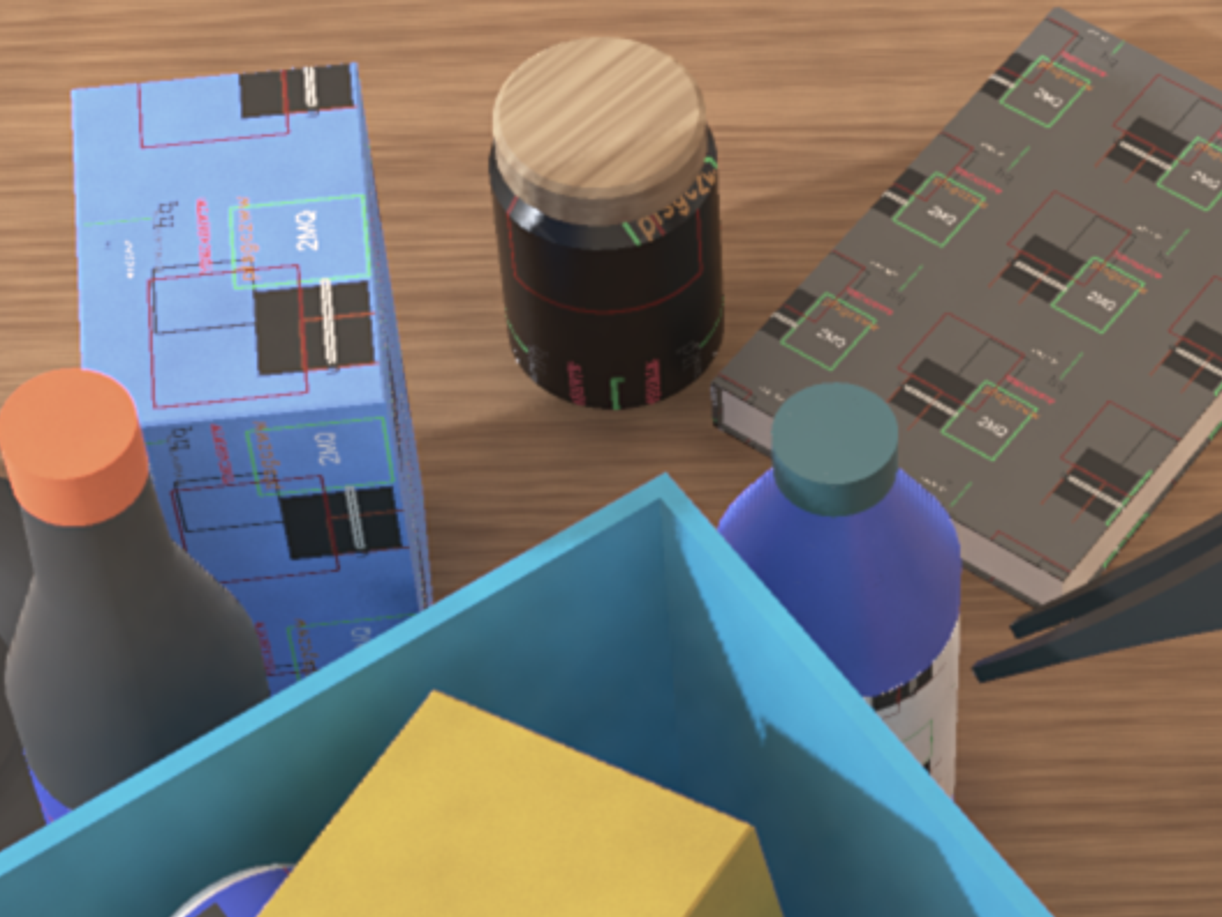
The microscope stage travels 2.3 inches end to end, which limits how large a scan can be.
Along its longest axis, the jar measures 4.2 inches.
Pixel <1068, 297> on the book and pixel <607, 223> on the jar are 5.7 inches apart.
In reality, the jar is 2.4 inches wide.
